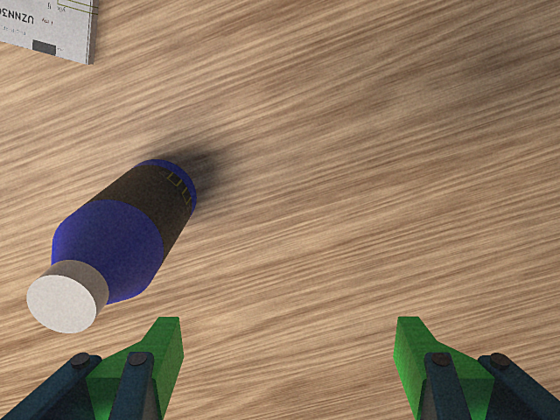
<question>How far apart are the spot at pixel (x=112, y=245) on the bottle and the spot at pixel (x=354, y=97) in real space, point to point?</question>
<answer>Around 0.178 m</answer>
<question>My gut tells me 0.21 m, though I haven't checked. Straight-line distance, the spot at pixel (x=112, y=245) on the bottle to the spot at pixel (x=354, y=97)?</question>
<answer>Around 0.178 m</answer>
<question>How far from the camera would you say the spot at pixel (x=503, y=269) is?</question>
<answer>Around 0.319 m</answer>
